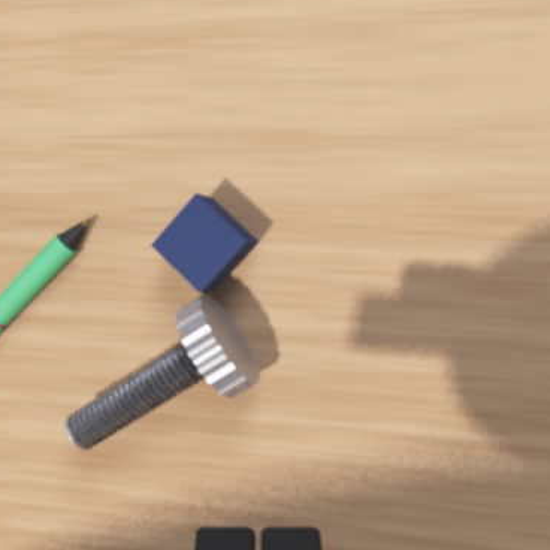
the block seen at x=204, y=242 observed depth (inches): 9.2
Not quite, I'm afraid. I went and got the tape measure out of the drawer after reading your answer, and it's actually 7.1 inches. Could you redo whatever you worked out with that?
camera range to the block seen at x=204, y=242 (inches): 7.1
